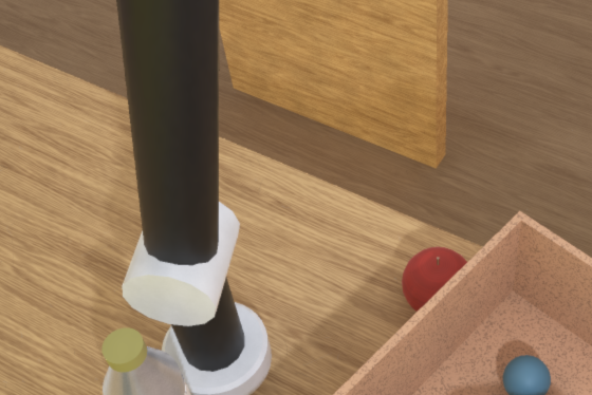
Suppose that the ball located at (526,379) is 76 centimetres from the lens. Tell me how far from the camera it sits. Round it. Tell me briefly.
The depth is 76 centimetres.
